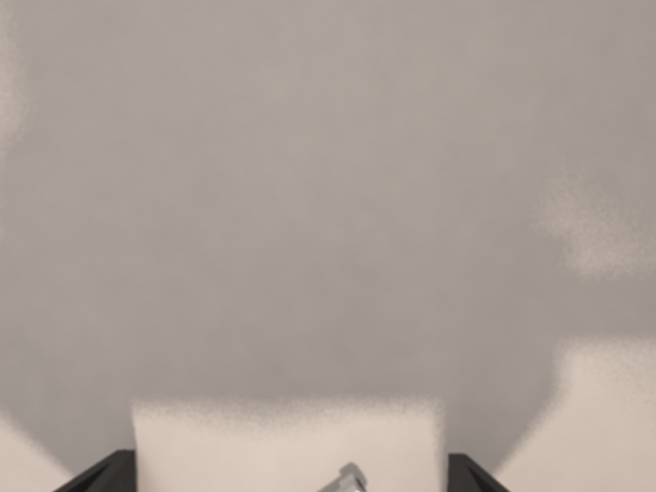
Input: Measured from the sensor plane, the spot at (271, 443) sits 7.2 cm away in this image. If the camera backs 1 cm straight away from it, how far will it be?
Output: 8.2 cm
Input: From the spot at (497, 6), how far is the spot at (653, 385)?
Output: 4.5 cm
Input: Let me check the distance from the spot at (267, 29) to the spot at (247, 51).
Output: 0.3 cm
